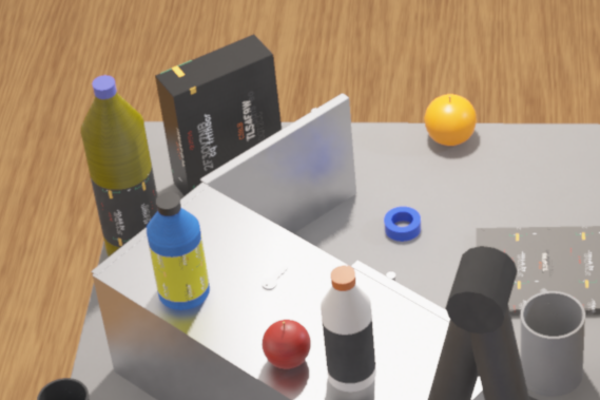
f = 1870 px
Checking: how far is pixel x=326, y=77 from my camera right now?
Somewhere near 4.29m.
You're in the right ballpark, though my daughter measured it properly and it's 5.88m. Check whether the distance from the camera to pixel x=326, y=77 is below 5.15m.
No
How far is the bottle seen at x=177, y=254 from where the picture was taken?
3.17m from the camera.
